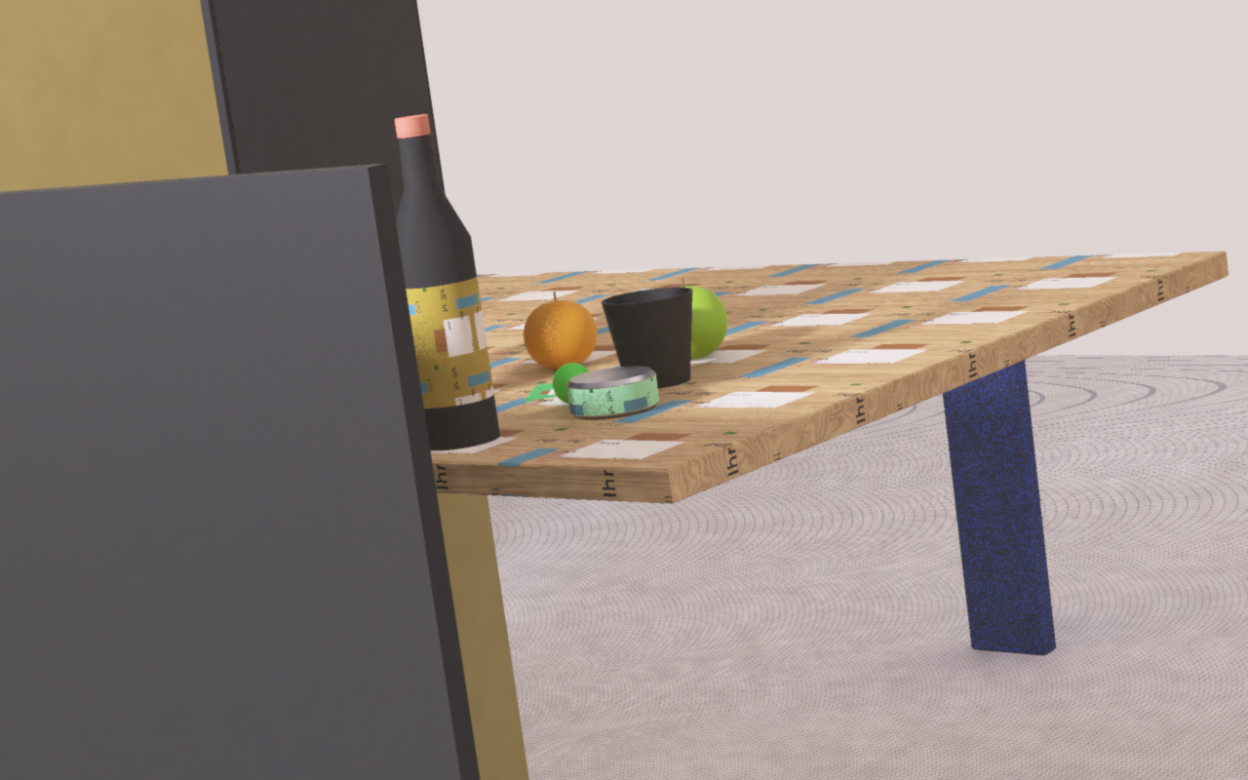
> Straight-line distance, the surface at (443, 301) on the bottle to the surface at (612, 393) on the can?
0.18 meters
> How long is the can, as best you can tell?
0.08 meters
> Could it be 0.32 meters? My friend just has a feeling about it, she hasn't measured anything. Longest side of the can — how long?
0.08 meters
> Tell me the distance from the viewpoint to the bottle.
2.23 meters
